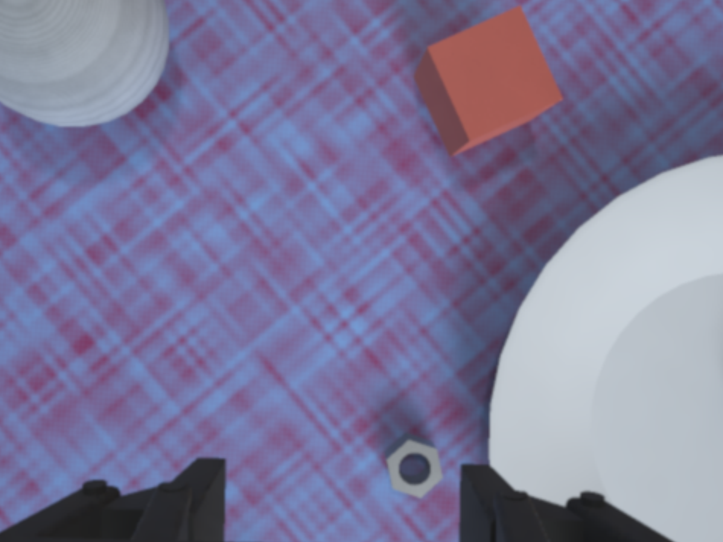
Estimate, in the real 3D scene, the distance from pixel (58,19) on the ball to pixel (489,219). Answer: about 163 mm
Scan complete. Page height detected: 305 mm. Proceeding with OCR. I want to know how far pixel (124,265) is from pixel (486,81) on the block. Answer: about 151 mm
